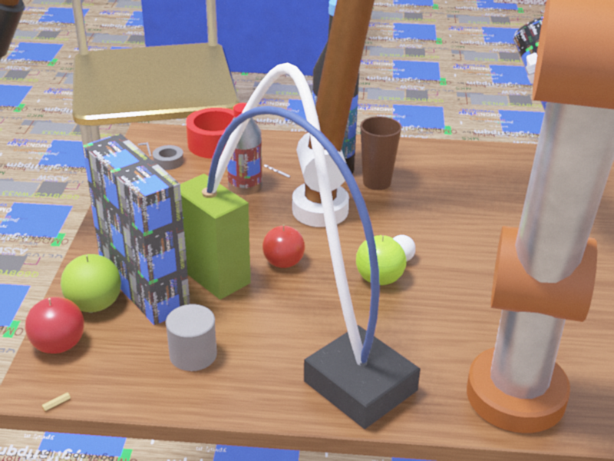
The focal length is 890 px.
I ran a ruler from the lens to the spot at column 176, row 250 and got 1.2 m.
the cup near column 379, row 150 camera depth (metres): 1.479
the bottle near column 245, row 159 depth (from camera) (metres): 1.474
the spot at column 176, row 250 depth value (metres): 1.2
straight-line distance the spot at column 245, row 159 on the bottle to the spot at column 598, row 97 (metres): 0.801
